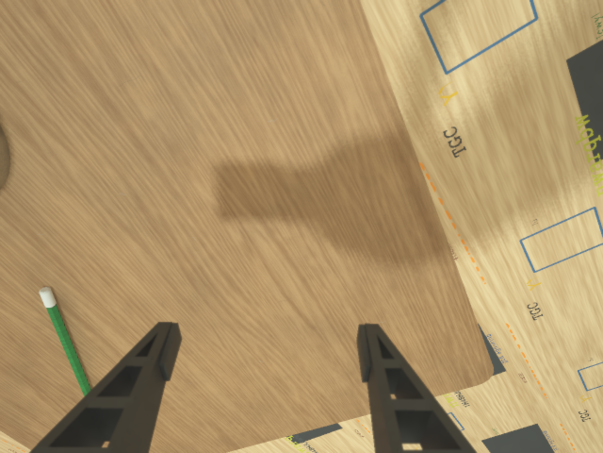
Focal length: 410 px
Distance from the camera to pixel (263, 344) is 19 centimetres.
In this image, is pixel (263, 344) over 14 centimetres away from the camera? Yes.
